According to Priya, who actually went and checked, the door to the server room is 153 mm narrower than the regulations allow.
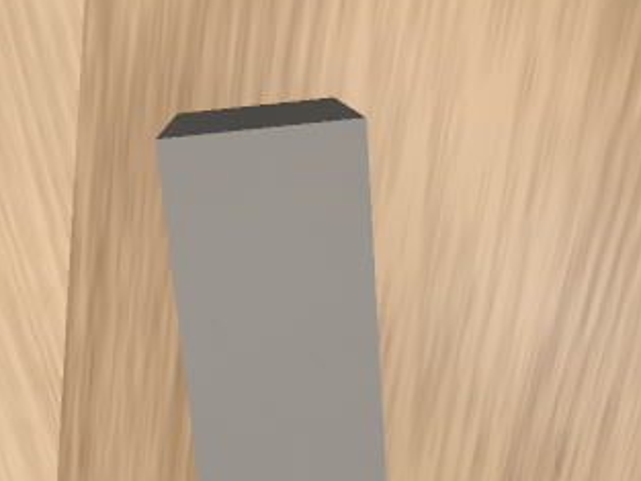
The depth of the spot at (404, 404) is 211 mm.
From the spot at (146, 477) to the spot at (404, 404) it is 67 mm.
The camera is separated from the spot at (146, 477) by 209 mm.
